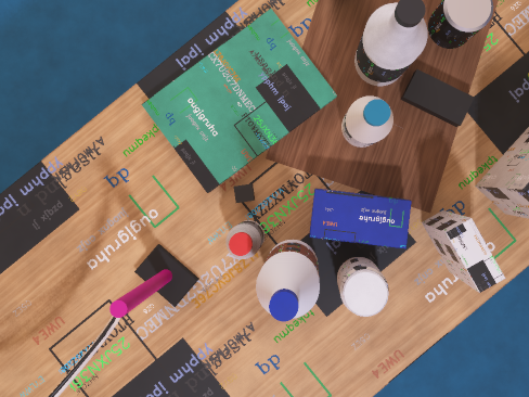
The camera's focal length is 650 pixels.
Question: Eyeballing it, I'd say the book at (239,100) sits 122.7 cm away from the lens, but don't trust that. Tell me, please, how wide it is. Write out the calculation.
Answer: Depth ≈ 95.0 cm
Opposite edges: (206, 57), (272, 144)
Apparent size = √((272 - 206)² + (144 - 57)²) = 109 px
Actual size = depth × apparent size / focal length = 95.0 × 109 / 650 = 15.9 cm
